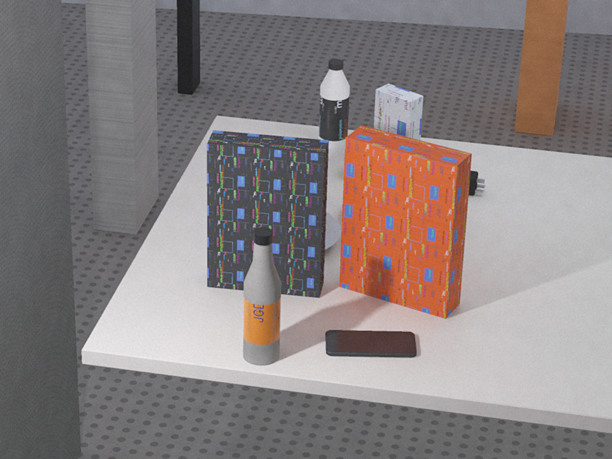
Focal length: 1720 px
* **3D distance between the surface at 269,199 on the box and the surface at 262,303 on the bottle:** 0.24 m
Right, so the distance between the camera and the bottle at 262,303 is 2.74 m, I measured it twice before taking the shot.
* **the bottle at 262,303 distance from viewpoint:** 2.74 m
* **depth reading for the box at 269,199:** 2.91 m
